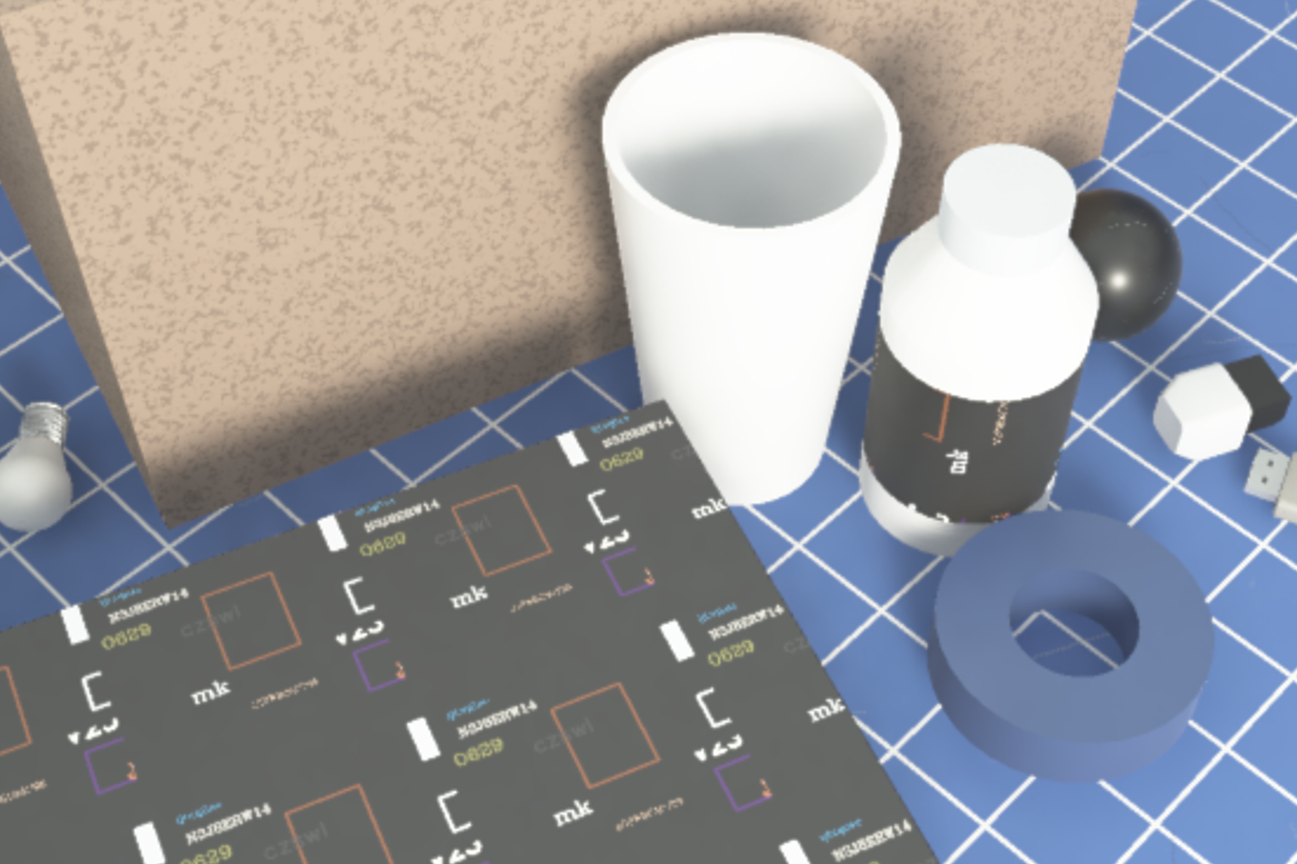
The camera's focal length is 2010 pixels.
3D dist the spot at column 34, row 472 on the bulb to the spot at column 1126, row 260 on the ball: 291 millimetres
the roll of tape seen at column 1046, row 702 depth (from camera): 478 millimetres
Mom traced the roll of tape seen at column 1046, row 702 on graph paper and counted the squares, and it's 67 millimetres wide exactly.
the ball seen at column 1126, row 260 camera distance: 542 millimetres
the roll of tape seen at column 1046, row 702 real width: 67 millimetres
